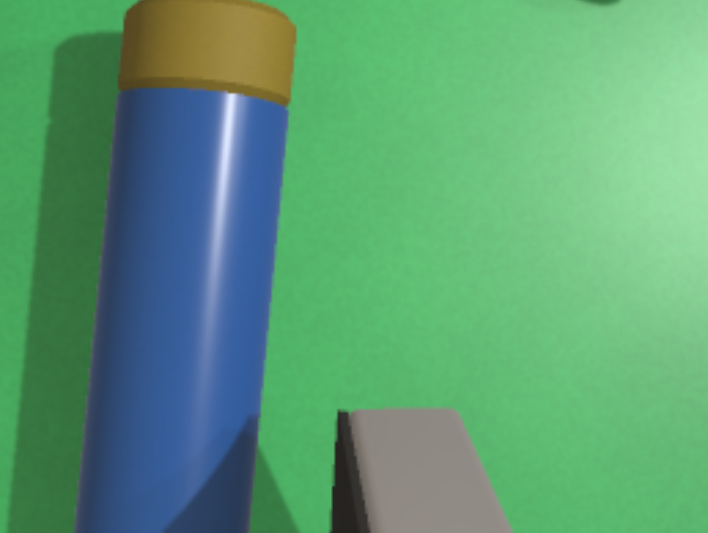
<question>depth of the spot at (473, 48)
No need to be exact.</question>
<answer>~0.13 m.</answer>
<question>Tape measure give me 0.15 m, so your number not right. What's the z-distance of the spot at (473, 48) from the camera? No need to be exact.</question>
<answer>0.15 m.</answer>
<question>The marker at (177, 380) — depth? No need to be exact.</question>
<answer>~0.12 m.</answer>
